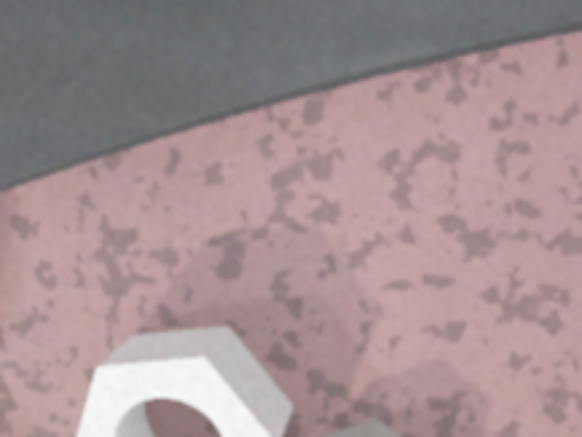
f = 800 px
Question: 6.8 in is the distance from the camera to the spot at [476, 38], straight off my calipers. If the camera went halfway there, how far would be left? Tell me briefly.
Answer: Going by the figure you gave, it's 3.4 in.

